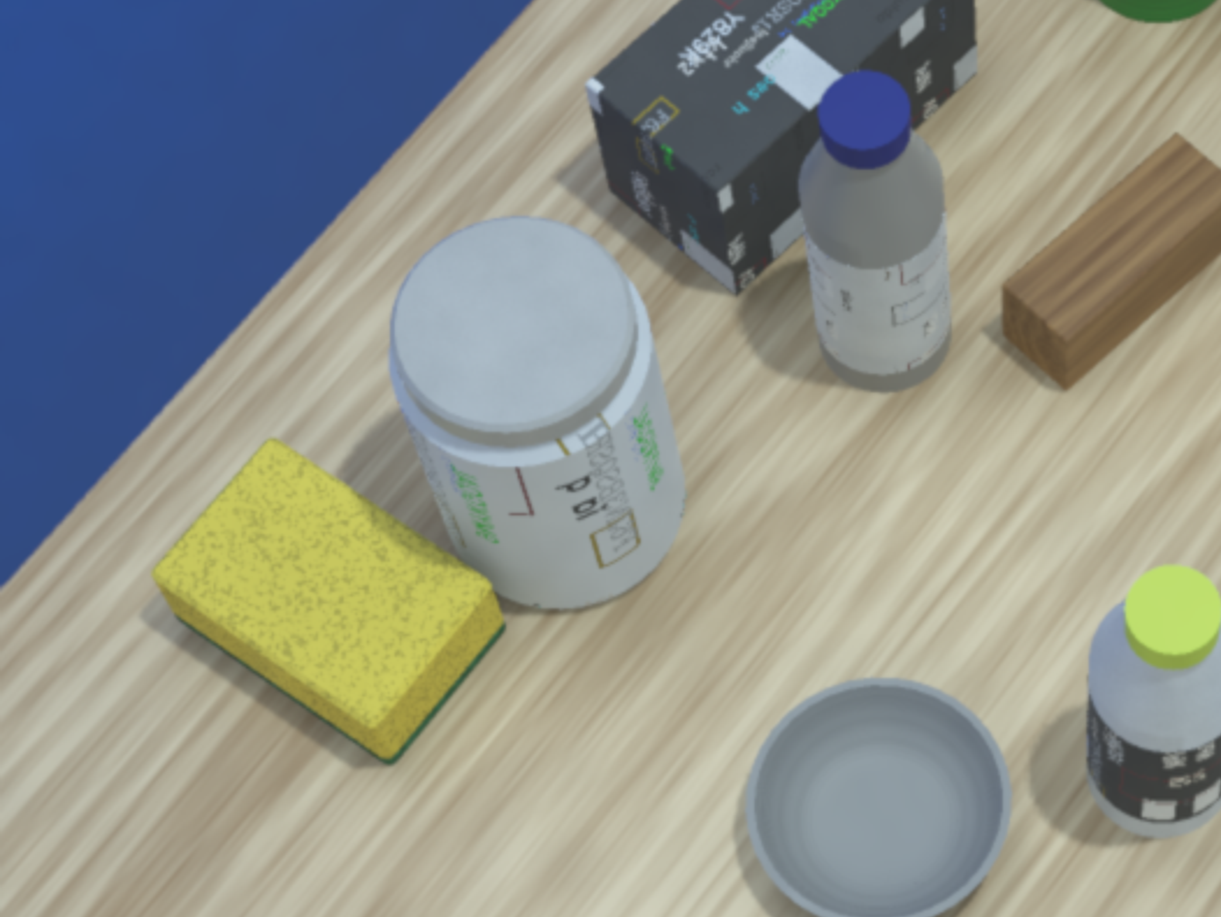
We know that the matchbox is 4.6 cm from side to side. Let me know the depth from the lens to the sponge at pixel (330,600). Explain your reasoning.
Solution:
Physical size ≈ 7.1 cm
Edges: (269, 684), (387, 514)
Apparent size = √((387 - 269)² + (684 - 514)²) = 207 px
Focal length ≈ 3360 px
Distance from the camera = focal length × physical size / apparent size = 3360 × 7.1 / 207 = 115.2 cm
